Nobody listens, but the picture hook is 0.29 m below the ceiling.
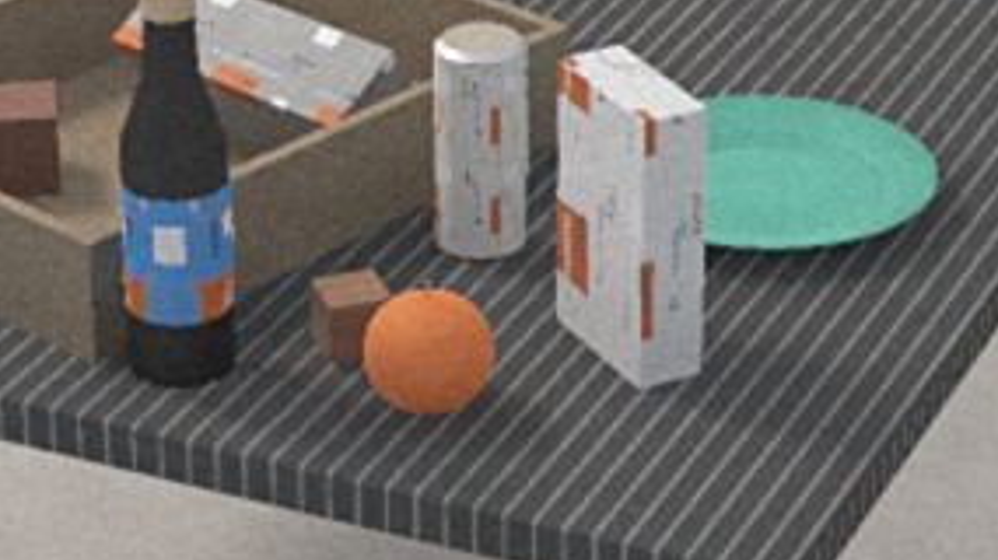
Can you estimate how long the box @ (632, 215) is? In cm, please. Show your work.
Depth ≈ 208.7 cm
Opposite edges: (632, 54), (632, 379)
Span in pixels = 379 - 54 = 325 px
Focal length ≈ 3800 px
Real span = depth · span in pixels / focal length = 208.7 · 325 / 3800 = 17.8 cm
